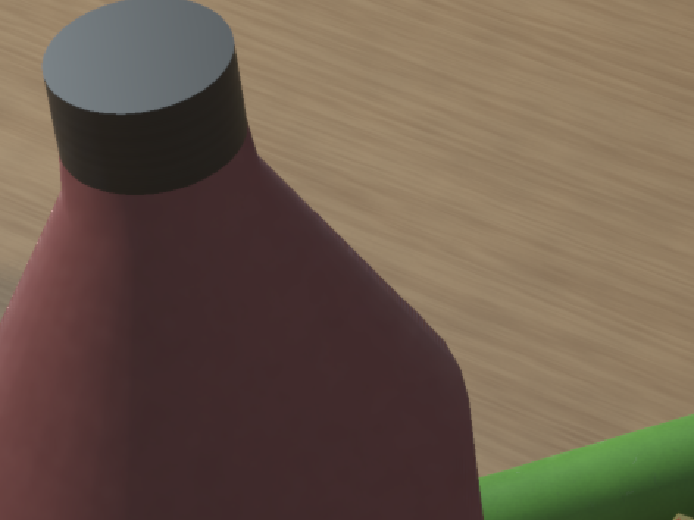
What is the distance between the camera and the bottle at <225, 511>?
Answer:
619 mm.
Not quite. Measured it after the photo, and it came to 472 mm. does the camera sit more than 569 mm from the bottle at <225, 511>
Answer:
No.
